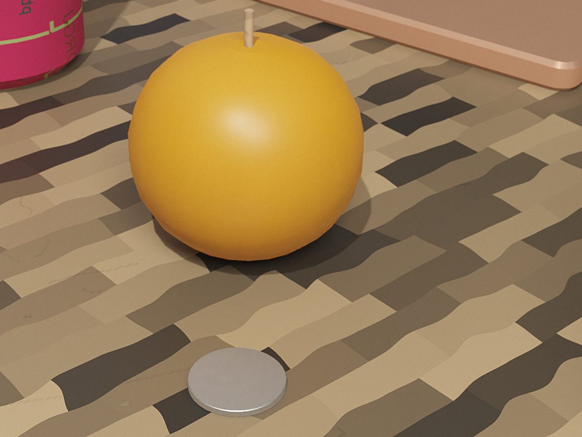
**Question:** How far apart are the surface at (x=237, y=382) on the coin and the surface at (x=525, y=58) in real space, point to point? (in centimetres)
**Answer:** 21.2 centimetres.

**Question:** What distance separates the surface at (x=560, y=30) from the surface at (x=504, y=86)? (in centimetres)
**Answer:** 4 centimetres.

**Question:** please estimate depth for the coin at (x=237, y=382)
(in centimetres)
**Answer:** 28.9 centimetres.

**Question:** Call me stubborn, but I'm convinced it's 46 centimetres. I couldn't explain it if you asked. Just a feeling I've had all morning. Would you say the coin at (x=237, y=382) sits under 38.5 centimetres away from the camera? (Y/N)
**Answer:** Y.

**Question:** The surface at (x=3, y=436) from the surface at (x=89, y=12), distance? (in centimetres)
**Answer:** 26 centimetres.

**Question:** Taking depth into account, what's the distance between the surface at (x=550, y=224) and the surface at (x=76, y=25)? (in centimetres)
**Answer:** 19.3 centimetres.

